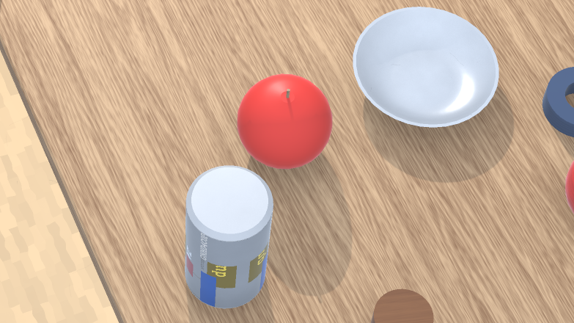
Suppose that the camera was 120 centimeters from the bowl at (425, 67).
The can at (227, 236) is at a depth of 98 centimeters.
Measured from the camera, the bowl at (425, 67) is 120 centimeters away.
